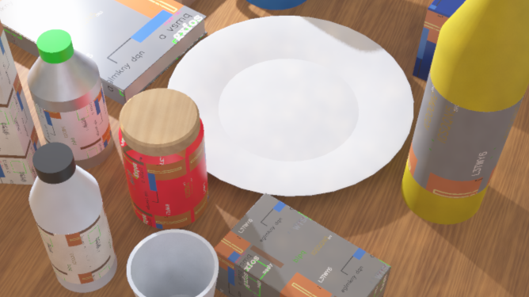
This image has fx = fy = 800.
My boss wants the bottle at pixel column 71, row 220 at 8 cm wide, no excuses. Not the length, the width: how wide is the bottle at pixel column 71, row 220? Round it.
5 cm
